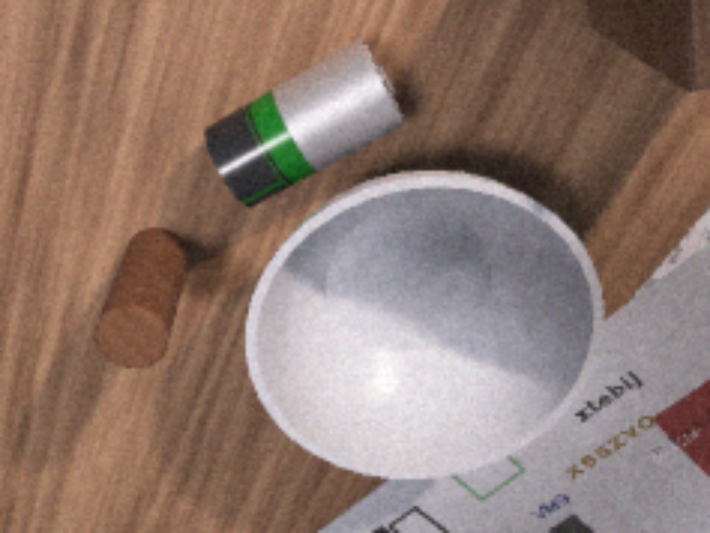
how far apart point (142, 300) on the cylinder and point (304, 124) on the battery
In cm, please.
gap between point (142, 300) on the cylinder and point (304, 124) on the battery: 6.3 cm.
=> 6.3
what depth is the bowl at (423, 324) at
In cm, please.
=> 27
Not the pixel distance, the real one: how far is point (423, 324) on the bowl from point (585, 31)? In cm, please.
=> 10.3
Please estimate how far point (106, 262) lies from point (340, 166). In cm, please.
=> 8.1
